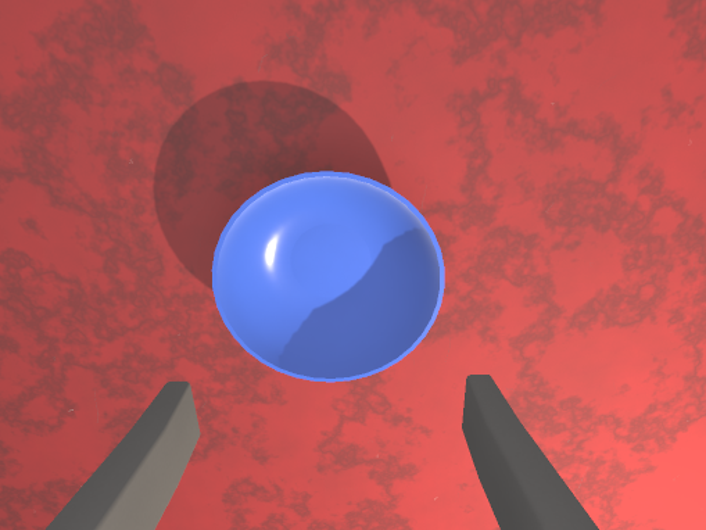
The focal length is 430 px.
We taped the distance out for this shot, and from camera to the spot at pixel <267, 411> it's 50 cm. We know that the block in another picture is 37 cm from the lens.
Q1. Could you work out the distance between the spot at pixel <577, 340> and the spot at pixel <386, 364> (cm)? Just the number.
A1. 22.6

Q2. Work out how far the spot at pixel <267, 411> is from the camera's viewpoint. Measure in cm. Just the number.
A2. 50

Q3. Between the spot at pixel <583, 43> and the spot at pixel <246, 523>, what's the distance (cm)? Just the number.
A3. 66.1

